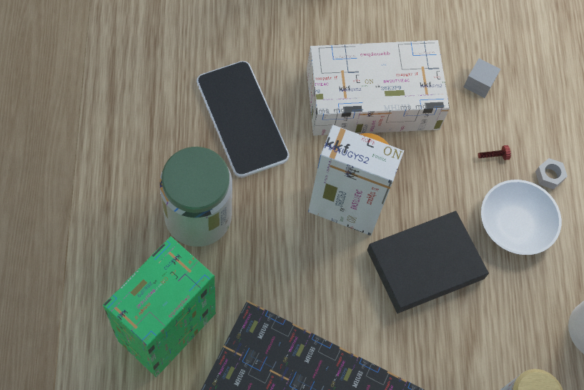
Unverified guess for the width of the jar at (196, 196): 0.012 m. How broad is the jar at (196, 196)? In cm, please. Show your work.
Distance ≈ 116.2 cm
Opposite edges: (161, 196), (231, 196)
Apparent size = 231 - 161 = 70 px
Focal length ≈ 1000 px
Actual size = distance * apparent size / focal length = 116.2 * 70 / 1000 = 8.1 cm
